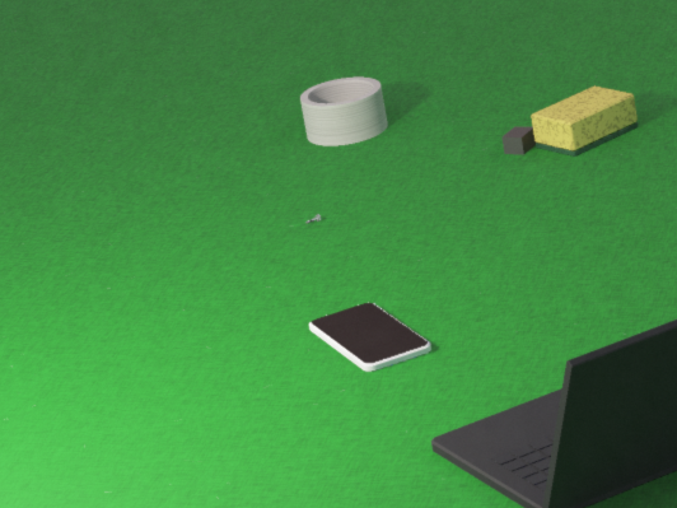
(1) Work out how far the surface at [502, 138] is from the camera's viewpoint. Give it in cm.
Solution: 362
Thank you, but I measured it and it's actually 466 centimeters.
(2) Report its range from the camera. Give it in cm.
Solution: 466
